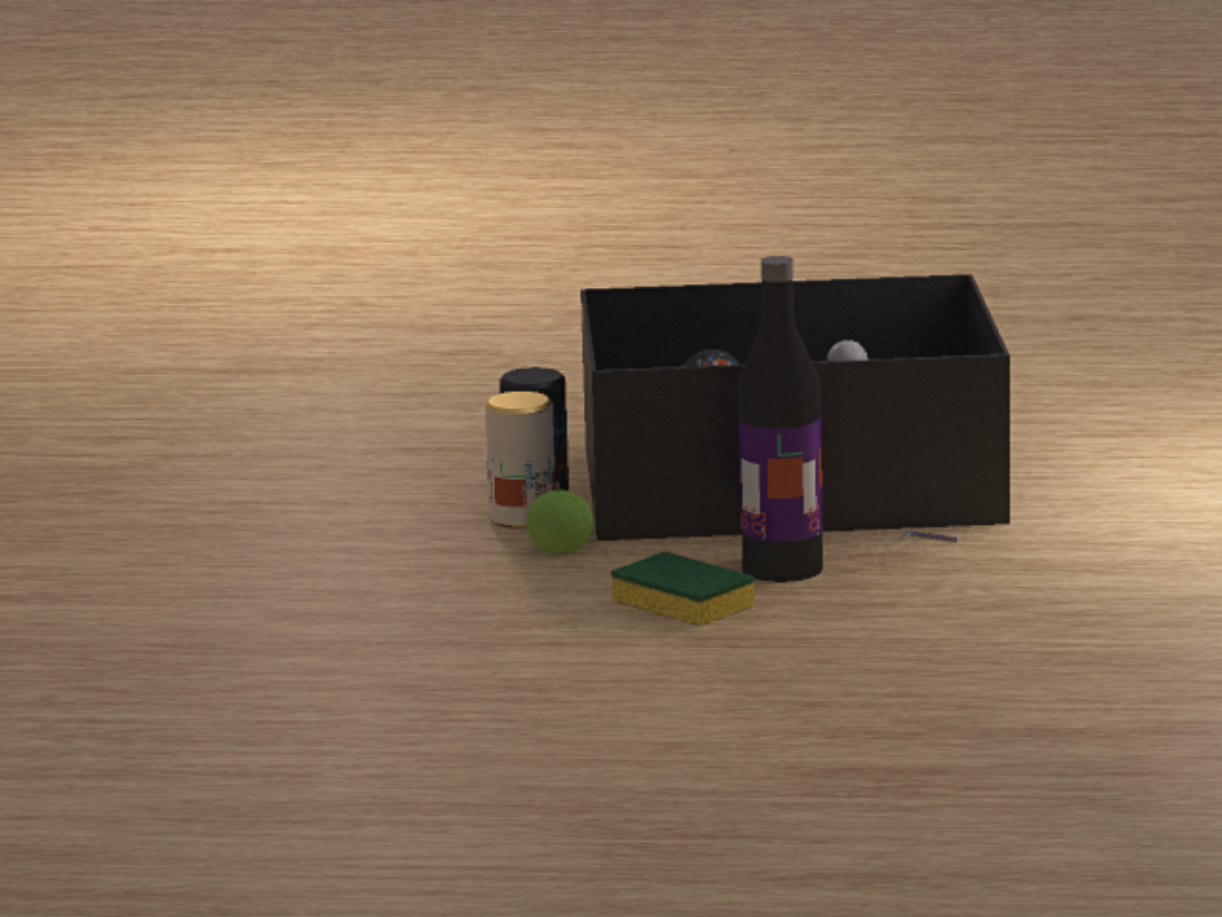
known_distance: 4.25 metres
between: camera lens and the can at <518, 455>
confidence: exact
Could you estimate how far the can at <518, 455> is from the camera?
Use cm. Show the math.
Distance from the camera = 425.0 cm (as stated)
So the depth is 425.0 cm.
